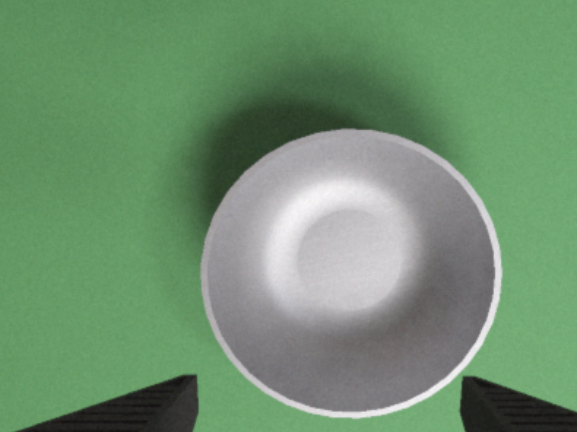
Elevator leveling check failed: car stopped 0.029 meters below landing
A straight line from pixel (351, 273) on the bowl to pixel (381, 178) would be 0.054 meters long.
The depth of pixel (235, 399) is 0.306 meters.
